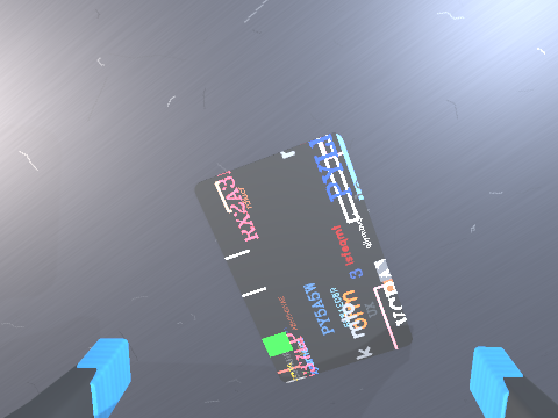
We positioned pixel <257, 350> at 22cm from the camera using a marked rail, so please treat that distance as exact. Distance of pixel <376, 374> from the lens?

Roughly 21.9cm

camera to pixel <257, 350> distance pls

22cm

